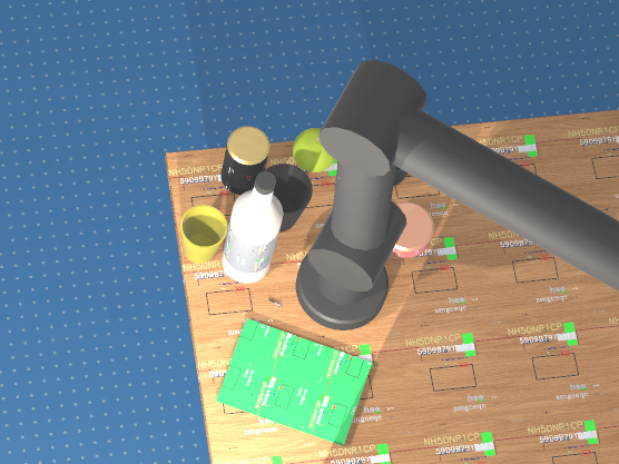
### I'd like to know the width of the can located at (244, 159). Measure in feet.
0.2 feet.

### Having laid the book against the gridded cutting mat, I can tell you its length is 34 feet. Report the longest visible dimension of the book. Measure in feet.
That 34 feet doesn't fit this picture. I'd estimate 0.7 feet.

